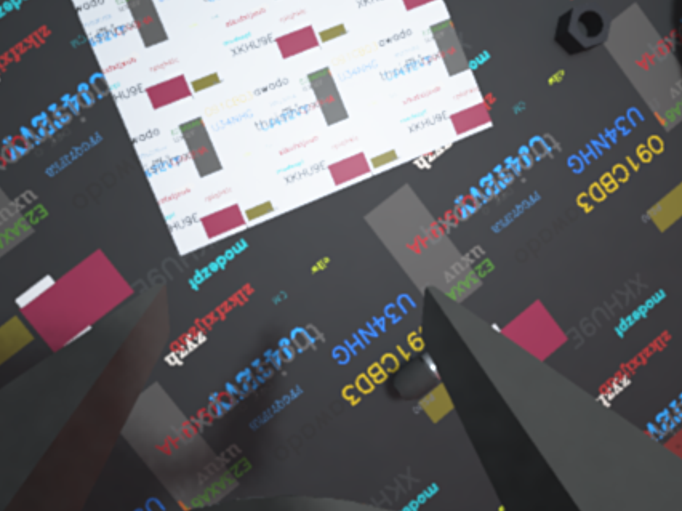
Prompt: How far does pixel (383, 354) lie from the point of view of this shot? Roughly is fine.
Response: Somewhere near 0.28 metres.

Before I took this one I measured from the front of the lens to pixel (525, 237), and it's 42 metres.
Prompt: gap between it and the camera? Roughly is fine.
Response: It looks closer to 0.29 metres, so I'd double-check that 42 metres.

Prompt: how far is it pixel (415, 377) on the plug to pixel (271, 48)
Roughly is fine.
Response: About 0.21 metres apart.

